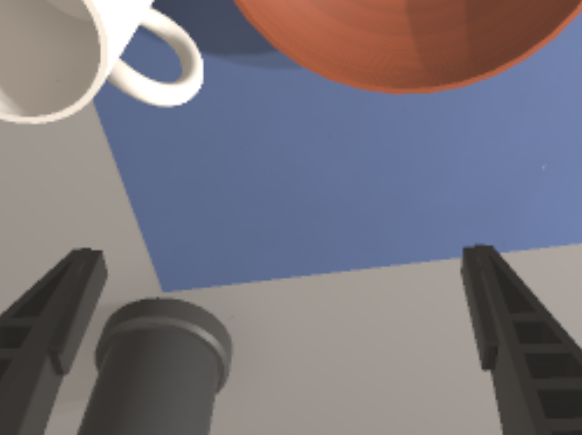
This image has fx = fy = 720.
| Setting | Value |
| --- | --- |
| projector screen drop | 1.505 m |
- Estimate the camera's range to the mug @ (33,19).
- roughly 0.347 m
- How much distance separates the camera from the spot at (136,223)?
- roughly 0.452 m
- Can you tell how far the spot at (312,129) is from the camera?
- roughly 0.406 m
